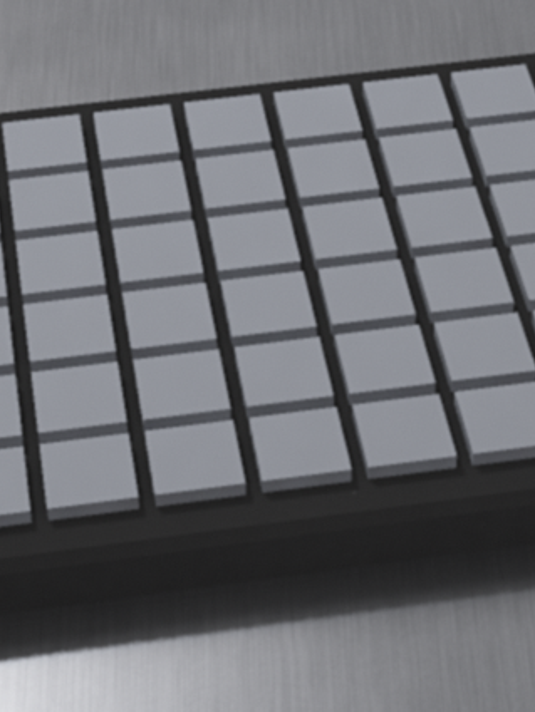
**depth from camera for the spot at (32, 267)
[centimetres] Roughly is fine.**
48

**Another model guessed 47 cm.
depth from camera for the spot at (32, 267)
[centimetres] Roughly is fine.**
48

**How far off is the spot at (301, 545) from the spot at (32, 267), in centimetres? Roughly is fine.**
8

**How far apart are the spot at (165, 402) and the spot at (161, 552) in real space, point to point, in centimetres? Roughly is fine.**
3

